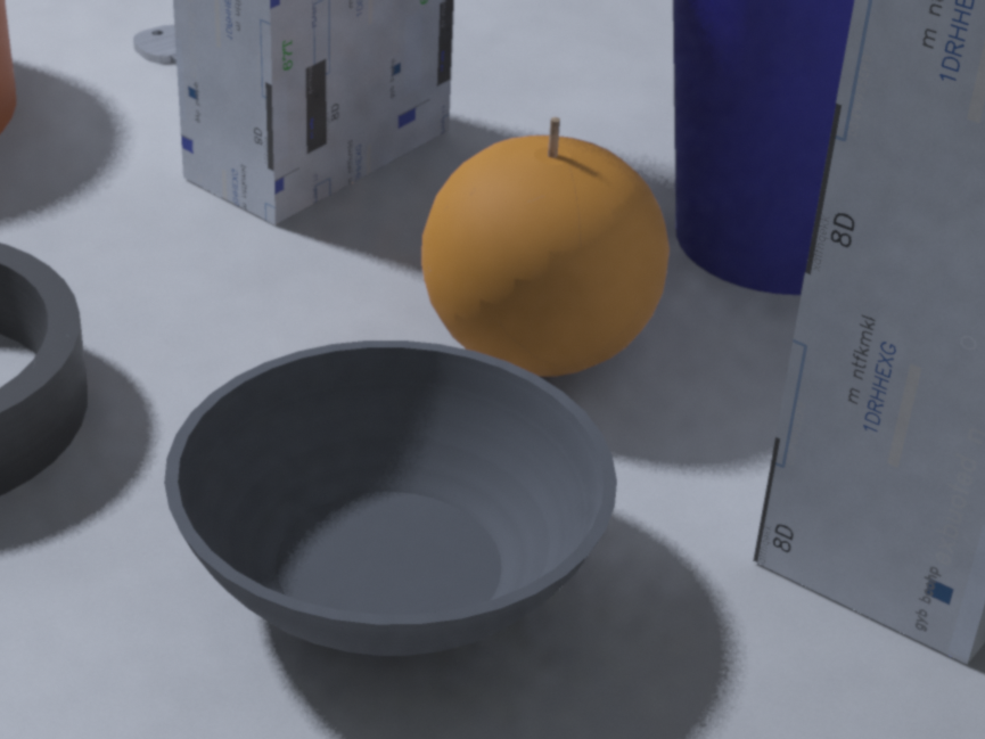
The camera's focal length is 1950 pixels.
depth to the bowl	47.4 centimeters.
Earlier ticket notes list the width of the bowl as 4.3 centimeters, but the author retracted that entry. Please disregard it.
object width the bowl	9.8 centimeters.
